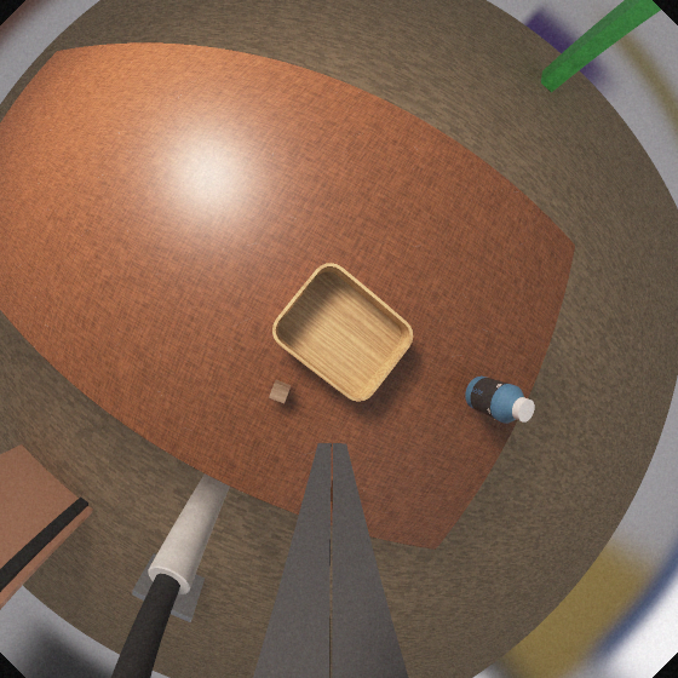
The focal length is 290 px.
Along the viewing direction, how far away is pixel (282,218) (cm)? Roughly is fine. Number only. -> 36
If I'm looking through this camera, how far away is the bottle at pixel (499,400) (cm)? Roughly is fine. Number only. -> 33
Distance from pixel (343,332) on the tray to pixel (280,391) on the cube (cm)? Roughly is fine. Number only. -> 11
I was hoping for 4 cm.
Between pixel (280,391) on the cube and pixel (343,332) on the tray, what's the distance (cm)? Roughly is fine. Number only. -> 11
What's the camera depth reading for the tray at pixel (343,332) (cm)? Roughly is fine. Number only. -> 38
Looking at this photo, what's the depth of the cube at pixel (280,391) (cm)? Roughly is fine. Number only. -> 35
